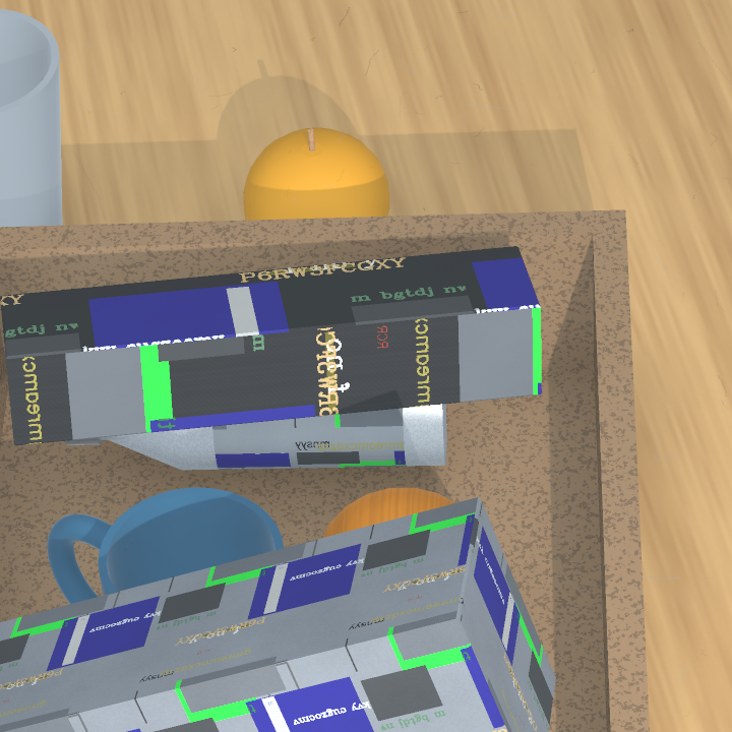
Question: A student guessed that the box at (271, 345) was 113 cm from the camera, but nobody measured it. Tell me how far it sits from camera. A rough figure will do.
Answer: Roughly 128 cm

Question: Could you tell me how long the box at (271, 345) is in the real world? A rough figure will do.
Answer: Roughly 20 cm

